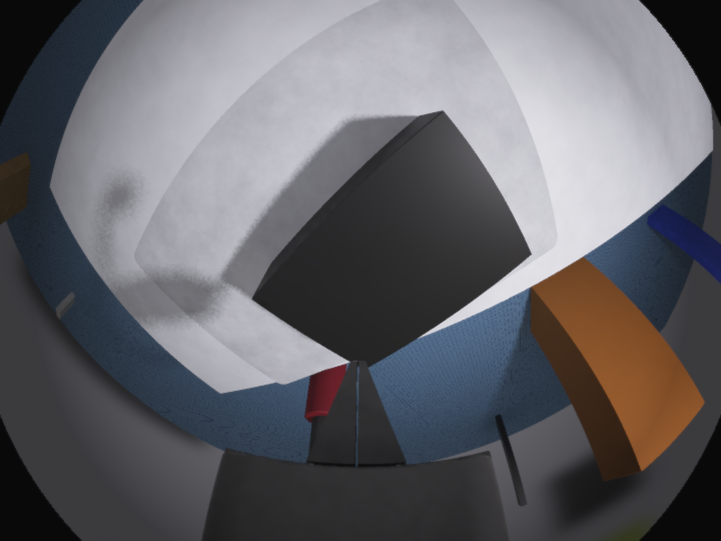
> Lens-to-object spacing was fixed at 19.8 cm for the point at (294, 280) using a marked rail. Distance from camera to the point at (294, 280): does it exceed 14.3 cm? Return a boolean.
true
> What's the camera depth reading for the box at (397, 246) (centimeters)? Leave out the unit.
18.3
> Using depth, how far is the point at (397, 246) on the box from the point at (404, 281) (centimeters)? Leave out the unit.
3.3
